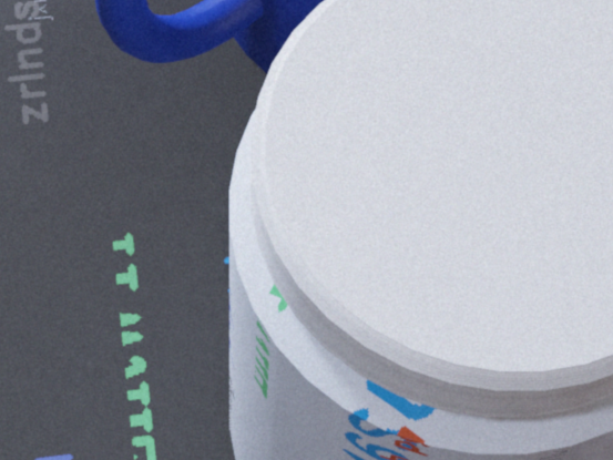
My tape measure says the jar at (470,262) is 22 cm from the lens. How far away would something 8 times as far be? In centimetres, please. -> 176 cm
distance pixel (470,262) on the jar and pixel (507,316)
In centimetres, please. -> 0.9 cm
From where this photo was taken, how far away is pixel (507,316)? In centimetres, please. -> 21.7 cm
